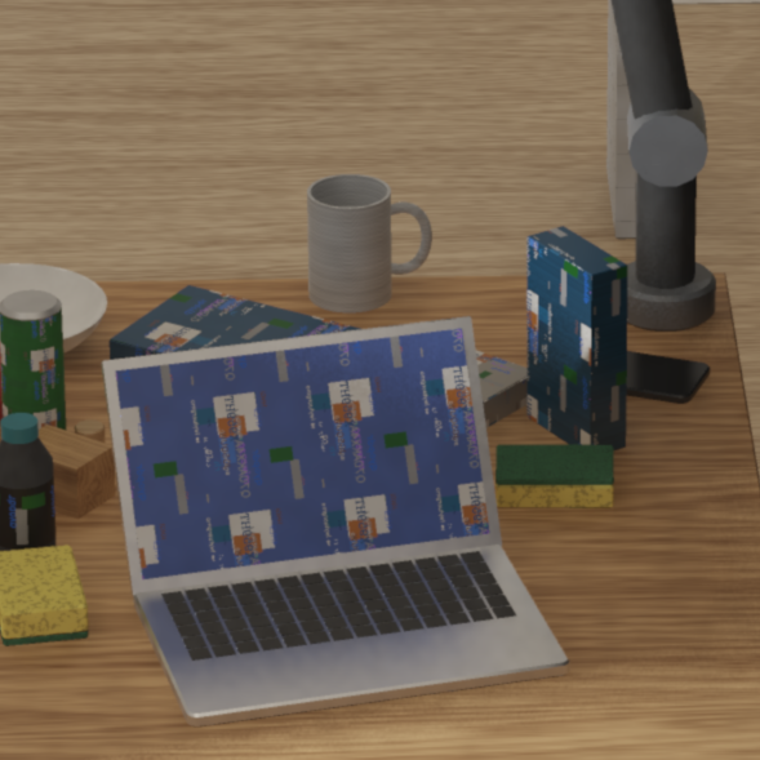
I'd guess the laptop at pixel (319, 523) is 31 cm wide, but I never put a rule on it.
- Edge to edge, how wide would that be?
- ~30 cm
